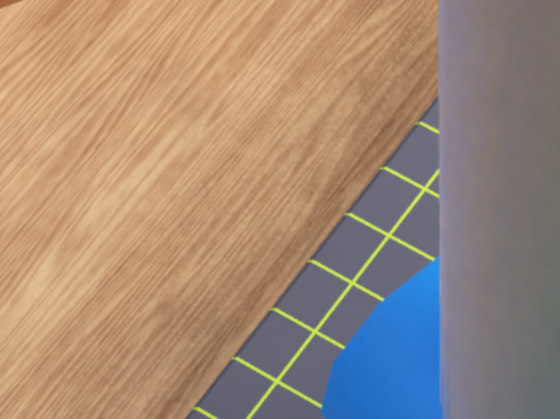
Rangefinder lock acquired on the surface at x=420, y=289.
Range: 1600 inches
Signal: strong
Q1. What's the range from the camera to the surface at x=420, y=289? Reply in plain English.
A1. It looks closer to 28.8 inches, so I'd double-check that 1600 inches.

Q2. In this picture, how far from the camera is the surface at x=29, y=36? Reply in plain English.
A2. I'd estimate 71.5 inches.

